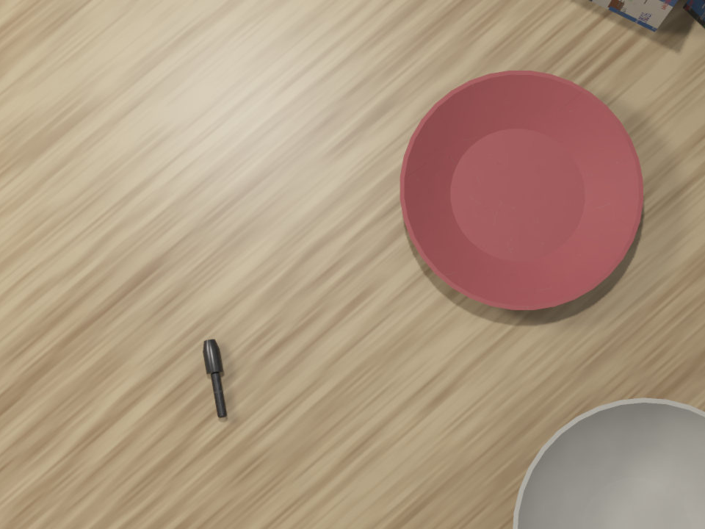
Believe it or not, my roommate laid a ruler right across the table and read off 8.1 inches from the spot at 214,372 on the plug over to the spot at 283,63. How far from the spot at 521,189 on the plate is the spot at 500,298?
3 inches
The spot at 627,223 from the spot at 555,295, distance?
2.6 inches
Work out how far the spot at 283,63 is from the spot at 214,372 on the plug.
8.1 inches
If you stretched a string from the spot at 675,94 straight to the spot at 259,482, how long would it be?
14.4 inches
